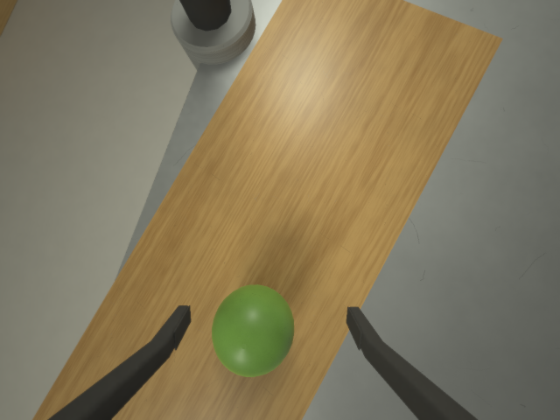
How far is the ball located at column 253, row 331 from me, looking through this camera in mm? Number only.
158

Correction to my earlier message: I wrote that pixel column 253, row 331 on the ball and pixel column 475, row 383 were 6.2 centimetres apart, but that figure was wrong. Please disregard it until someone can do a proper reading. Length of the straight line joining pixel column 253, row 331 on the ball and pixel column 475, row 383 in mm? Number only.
205

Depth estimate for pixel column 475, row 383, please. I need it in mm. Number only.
200

